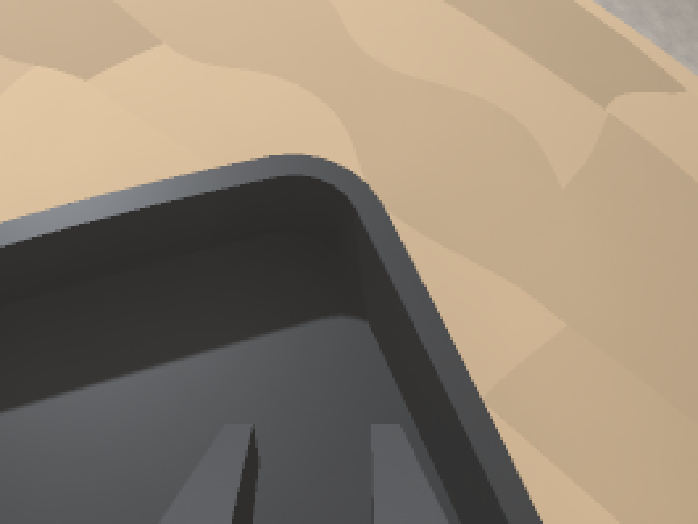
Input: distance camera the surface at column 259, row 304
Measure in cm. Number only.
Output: 17.8
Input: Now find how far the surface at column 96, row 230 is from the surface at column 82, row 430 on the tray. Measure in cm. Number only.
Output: 4.9
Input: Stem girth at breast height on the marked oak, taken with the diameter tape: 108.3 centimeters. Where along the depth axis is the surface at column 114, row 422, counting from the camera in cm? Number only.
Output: 15.4
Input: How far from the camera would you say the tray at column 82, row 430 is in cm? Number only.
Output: 15.1
